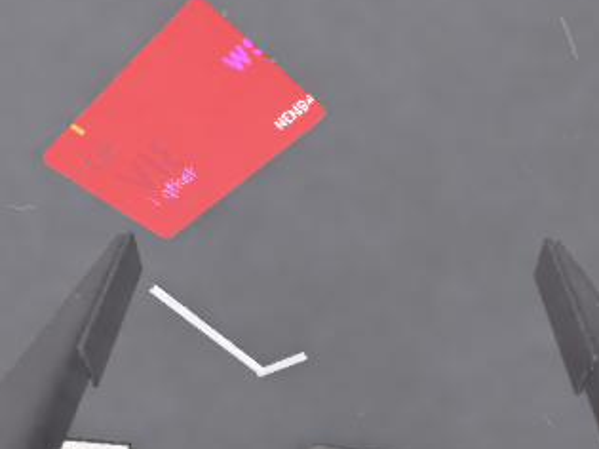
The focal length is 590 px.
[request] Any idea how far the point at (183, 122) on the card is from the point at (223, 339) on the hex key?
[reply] 4.6 inches
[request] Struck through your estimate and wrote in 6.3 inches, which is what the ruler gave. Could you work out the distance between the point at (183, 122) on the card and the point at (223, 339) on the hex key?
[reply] 6.3 inches
